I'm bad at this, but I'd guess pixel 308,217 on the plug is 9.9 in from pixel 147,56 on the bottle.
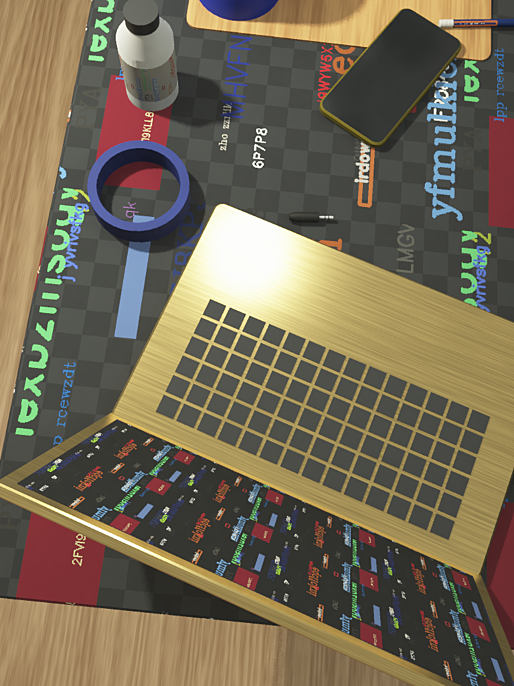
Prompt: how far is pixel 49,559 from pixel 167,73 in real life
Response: approx 17.3 in

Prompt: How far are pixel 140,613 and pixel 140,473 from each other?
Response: My estimate is 37.5 in.

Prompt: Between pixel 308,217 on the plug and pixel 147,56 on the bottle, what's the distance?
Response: Looks like 7.9 in.

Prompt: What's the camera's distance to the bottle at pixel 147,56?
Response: Maybe 25.7 in.

